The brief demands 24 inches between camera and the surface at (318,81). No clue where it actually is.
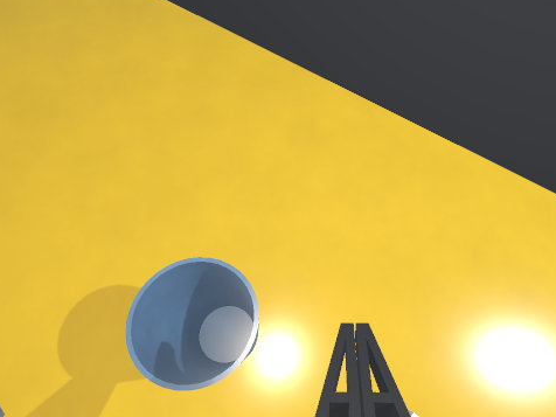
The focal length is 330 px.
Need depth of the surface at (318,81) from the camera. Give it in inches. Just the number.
17
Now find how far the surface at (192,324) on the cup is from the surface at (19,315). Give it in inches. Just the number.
6.4
